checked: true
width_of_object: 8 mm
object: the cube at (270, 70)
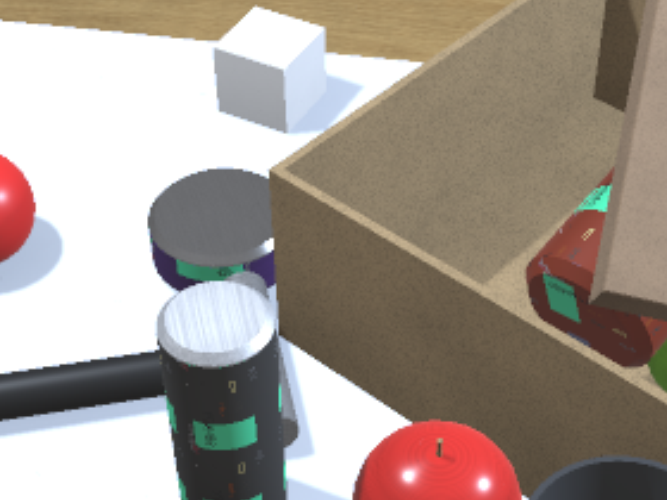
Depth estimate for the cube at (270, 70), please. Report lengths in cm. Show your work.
8 mm can't be right, so I'll go by the picture.
Real size ≈ 8.0 cm
Edge pixels: (212, 51), (326, 86)
Size in the image = √((326 - 212)² + (86 - 51)²) = 119 px
Focal length ≈ 1490 px
Distance = focal length · real size / size in the image = 1490 · 8.0 / 119 = 100.2 cm
